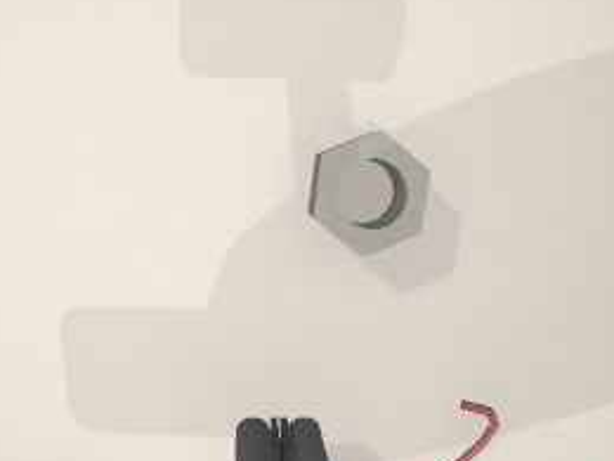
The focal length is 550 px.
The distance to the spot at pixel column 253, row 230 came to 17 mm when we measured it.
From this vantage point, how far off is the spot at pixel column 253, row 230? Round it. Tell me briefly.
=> About 17 cm, going by the photo. Is 17 mm a typo?
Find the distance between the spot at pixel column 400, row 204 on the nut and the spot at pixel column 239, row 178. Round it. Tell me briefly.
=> Looks like 5 cm.
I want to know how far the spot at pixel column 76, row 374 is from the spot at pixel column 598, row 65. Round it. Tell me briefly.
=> Close to 21 cm.
